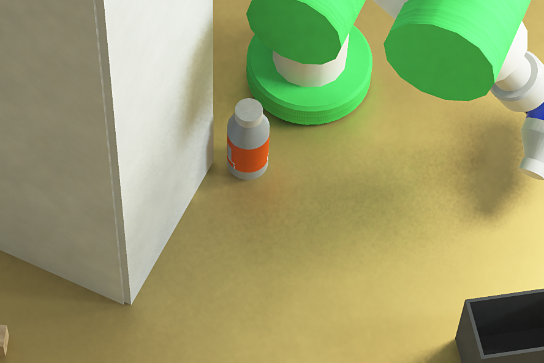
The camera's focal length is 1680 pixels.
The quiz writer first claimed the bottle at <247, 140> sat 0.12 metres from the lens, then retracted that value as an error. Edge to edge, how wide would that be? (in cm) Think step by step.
Distance from the camera ≈ 182.3 cm
Edge pixels: (227, 138), (268, 139)
Size in the image = √((268 - 227)² + (139 - 138)²) = 41 px
Real size = distance from the camera · size in the image / focal length = 182.3 · 41 / 1680 = 4.4 cm
